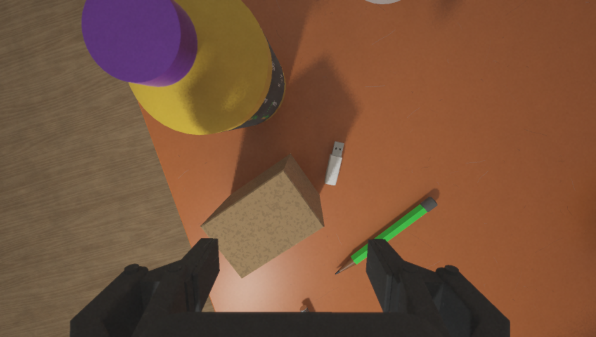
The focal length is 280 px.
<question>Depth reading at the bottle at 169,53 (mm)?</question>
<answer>The bottle at 169,53 sits about 83 mm away.</answer>
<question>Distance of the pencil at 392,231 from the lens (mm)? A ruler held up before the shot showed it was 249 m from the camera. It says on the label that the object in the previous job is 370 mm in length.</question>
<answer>It looks closer to 249 mm, so I'd double-check that 249 m.</answer>
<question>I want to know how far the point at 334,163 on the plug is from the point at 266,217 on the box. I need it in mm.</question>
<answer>Roughly 85 mm.</answer>
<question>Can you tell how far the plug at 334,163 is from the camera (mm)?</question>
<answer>The depth is 238 mm.</answer>
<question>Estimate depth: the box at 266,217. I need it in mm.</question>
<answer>Approximately 181 mm.</answer>
